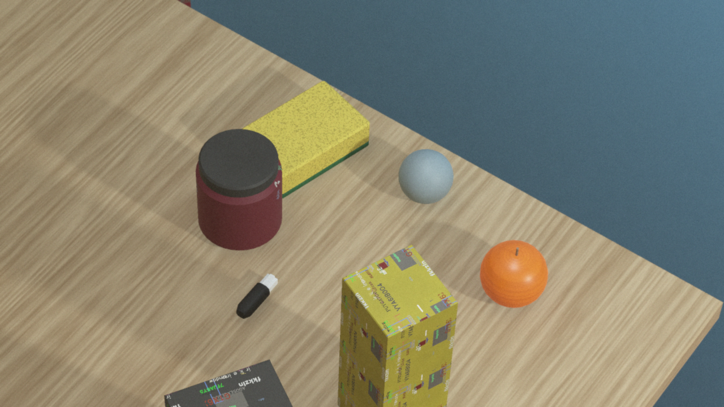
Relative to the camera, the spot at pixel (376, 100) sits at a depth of 8.8 feet.
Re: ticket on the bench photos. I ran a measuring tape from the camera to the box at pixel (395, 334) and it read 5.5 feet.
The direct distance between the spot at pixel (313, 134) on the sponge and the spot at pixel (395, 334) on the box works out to 1.3 feet.
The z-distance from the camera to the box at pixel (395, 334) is 5.5 feet.
